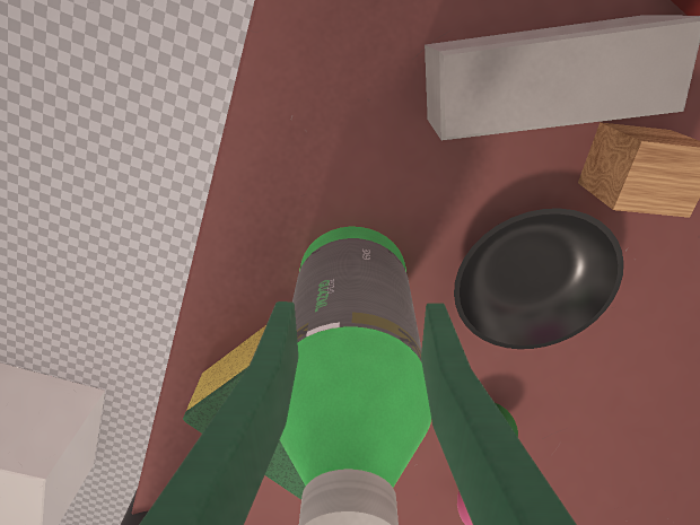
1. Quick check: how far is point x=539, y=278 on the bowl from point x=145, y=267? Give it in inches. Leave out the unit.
48.2
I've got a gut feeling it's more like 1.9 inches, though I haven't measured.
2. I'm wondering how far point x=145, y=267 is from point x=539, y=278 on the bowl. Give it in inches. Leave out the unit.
48.2
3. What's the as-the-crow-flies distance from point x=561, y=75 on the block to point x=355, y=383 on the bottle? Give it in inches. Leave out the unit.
5.4
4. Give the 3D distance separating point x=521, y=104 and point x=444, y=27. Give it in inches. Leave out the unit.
2.2
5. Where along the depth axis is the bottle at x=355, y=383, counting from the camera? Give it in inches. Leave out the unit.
5.9
